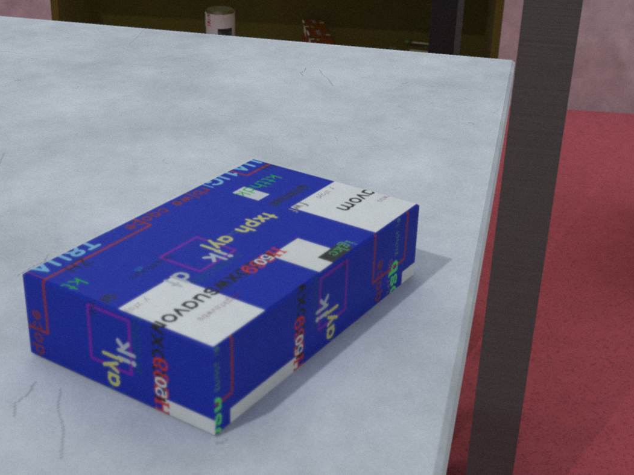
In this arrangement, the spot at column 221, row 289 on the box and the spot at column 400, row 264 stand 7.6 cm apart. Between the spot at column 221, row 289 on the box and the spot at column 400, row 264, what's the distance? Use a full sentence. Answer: The Euclidean distance from the spot at column 221, row 289 on the box to the spot at column 400, row 264 measures 7.6 cm.
